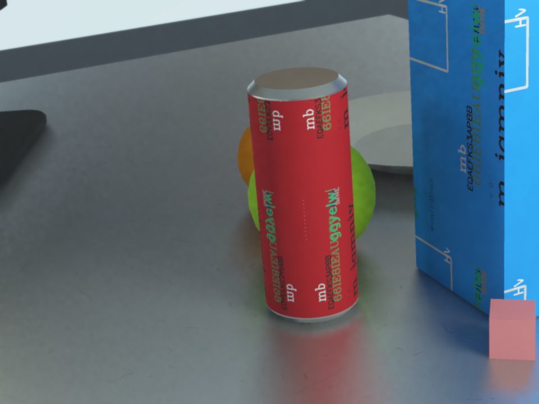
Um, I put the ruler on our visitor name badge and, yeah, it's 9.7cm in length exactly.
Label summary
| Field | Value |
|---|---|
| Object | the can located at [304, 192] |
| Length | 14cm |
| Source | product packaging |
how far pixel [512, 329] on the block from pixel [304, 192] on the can about 12.7cm
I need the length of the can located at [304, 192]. 14cm
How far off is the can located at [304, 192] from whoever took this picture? about 55.8cm
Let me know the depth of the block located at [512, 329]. about 53cm
